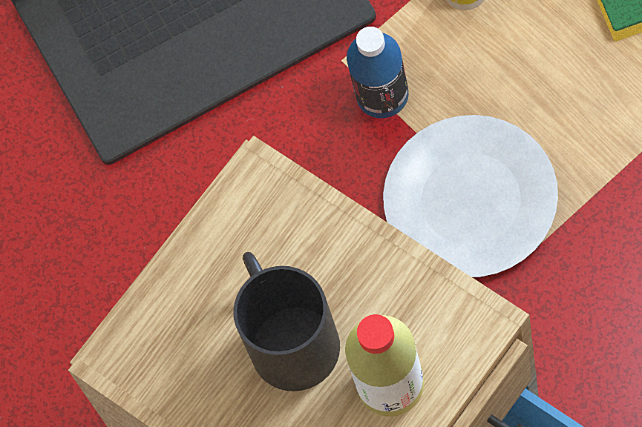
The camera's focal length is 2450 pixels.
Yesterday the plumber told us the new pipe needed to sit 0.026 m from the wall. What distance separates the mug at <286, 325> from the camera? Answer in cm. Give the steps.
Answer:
True size ≈ 8.2 cm
Opposite edges: (239, 333), (327, 303)
Size in the image = √((327 - 239)² + (333 - 303)²) = 93 px
Depth = focal length · true size / size in the image = 2450 · 8.2 / 93 = 216.0 cm
